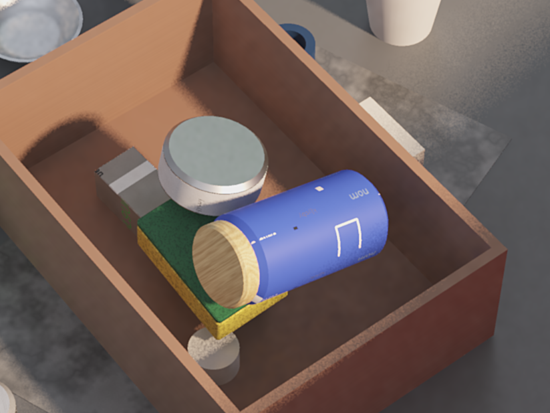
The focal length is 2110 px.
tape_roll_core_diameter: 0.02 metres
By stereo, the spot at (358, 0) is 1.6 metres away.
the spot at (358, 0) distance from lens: 1.6 metres
